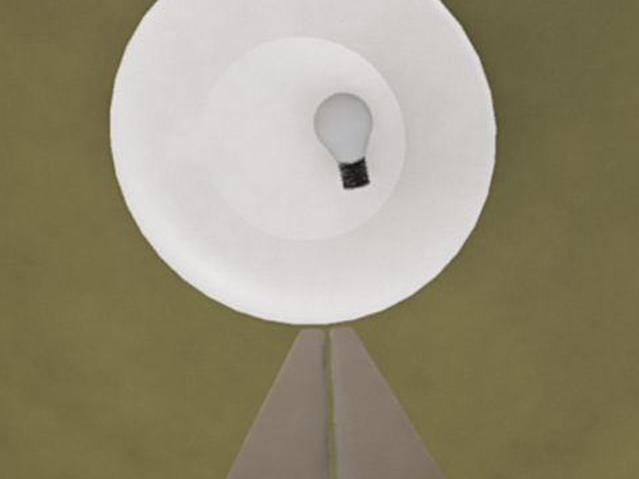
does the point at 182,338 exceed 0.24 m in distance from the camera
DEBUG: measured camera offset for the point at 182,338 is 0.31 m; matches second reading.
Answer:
Yep
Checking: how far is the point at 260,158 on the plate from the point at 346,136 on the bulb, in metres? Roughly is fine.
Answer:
Straight line: 0.05 m.
